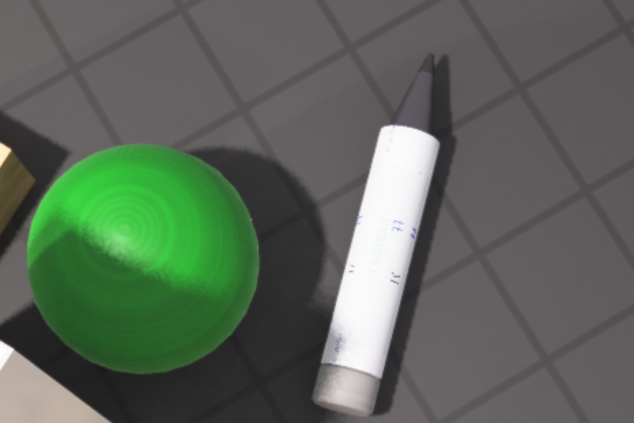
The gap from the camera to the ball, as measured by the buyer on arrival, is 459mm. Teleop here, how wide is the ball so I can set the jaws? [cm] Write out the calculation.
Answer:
Depth = 45.9 cm (as stated)
Edges: (61, 339), (223, 177)
Size in pixels = sqrt((223 - 61)^2 + (339 - 177)^2) = 229 px
Focal length ≈ 1620 px
True size = depth * size in pixels / focal length = 45.9 * 229 / 1620 = 6.5 cm
